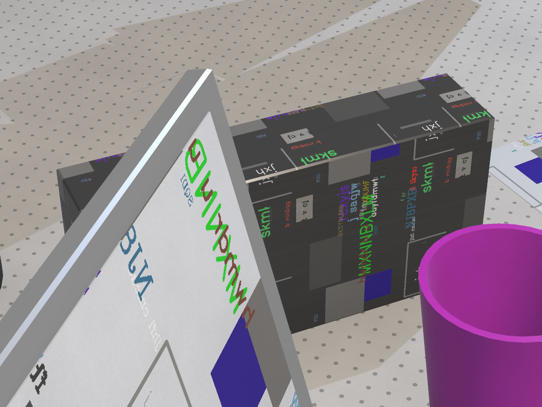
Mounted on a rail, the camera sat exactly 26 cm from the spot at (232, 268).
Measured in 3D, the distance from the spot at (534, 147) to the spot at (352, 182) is 13 cm.
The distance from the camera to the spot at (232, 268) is 26 cm.
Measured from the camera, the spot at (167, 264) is 23 cm away.
